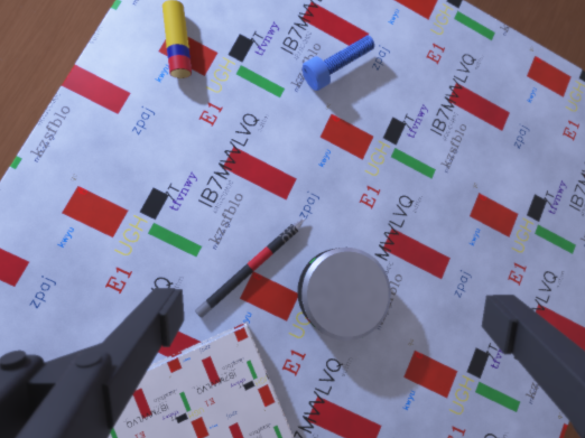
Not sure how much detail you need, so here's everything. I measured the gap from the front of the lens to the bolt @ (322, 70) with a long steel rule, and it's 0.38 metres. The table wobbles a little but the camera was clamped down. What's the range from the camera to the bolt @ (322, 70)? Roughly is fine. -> 0.38 metres.
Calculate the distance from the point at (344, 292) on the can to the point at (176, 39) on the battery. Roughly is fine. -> About 0.28 metres.
